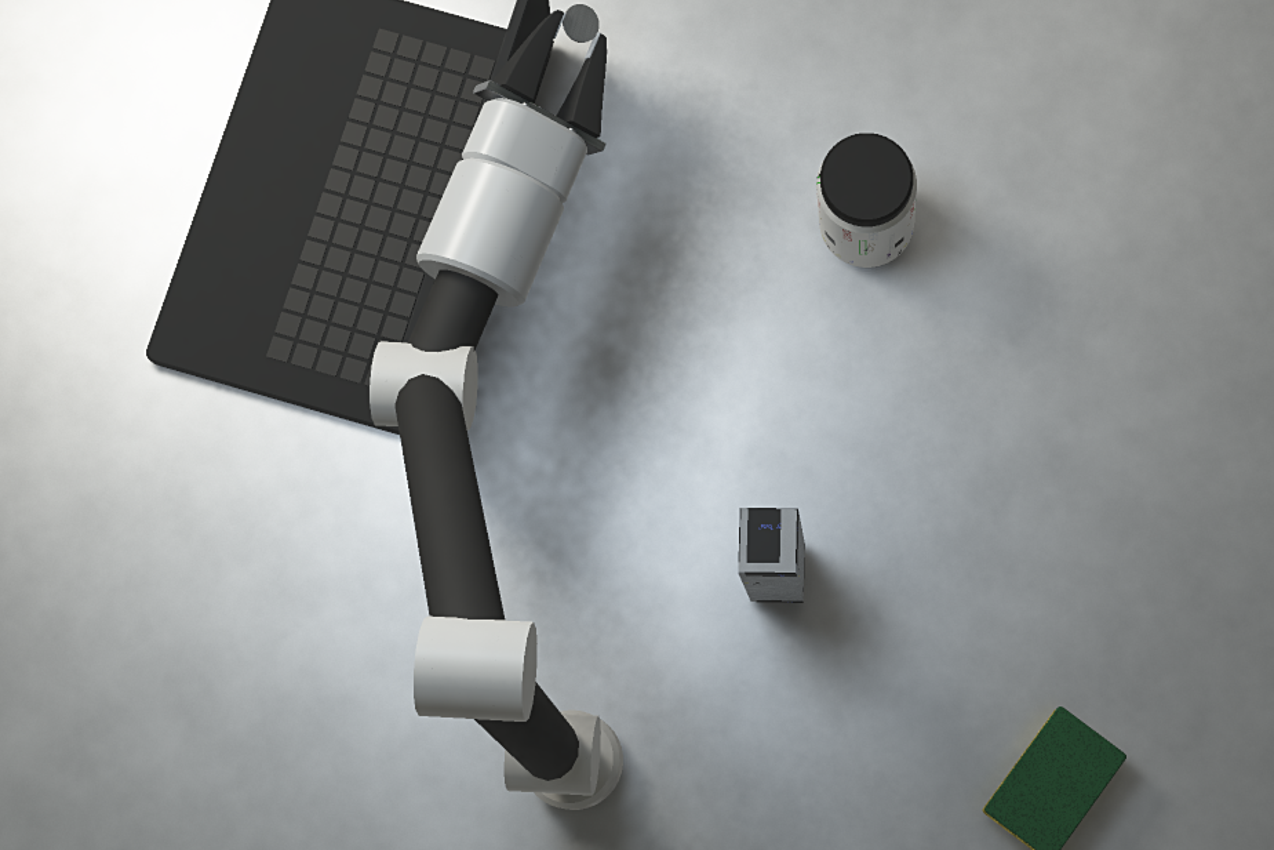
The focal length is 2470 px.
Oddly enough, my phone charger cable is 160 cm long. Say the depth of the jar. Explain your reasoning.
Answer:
True size ≈ 6.7 cm
Edges: (818, 200), (914, 200)
Size in pixels = 914 - 818 = 96 px
Distance = focal length · true size / size in pixels = 2470 · 6.7 / 96 = 172.4 cm
